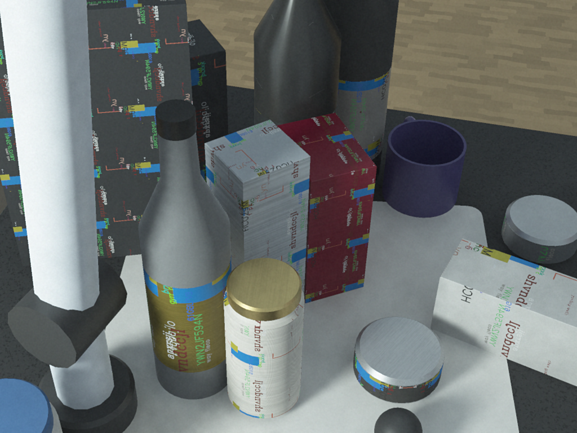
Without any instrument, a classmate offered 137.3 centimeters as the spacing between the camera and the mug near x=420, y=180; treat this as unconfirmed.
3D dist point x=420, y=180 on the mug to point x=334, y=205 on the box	18.4 centimeters
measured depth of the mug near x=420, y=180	99 centimeters
